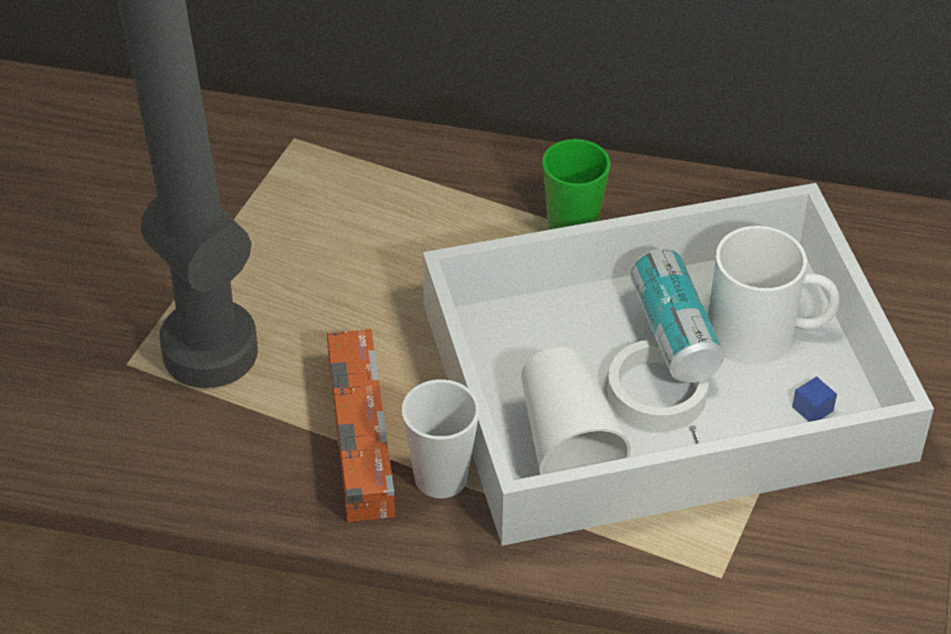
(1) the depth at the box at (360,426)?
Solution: 1.93 m
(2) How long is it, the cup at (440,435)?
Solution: 0.11 m
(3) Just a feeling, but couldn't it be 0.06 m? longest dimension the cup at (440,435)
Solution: 0.11 m
